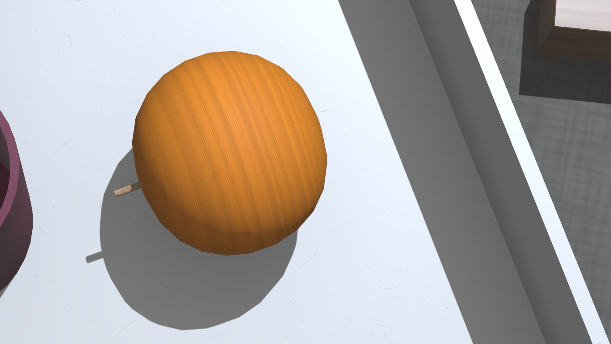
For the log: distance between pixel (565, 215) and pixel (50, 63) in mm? around 208 millimeters
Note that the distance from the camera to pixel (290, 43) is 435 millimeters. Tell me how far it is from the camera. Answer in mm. 435 millimeters
